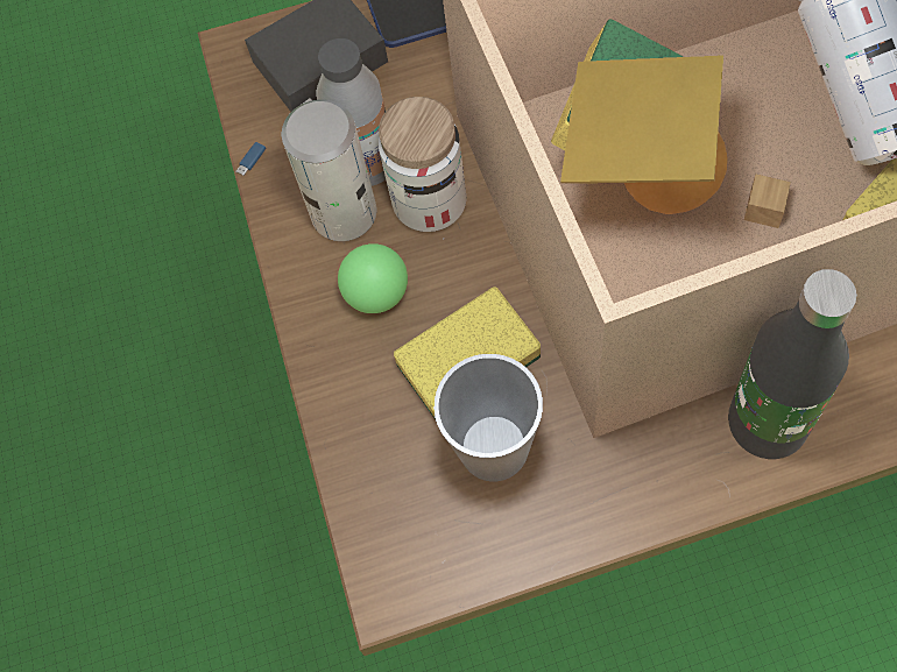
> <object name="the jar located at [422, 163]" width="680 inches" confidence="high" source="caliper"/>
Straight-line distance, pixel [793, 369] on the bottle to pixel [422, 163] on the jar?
12 inches
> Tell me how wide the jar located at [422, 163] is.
Roughly 2.2 inches. The 680 inches figure must have the wrong number or unit.
